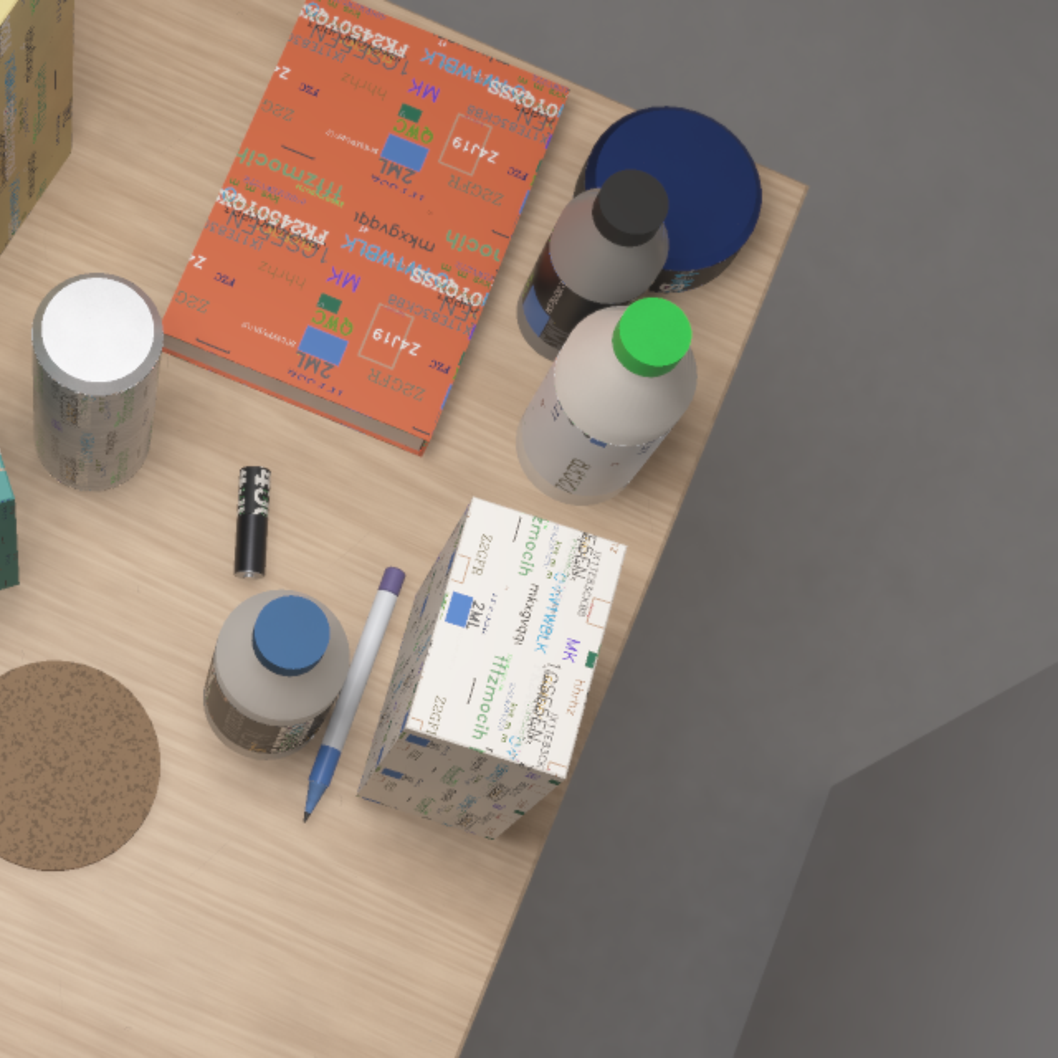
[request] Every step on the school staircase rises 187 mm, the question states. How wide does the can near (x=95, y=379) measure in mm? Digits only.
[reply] 50
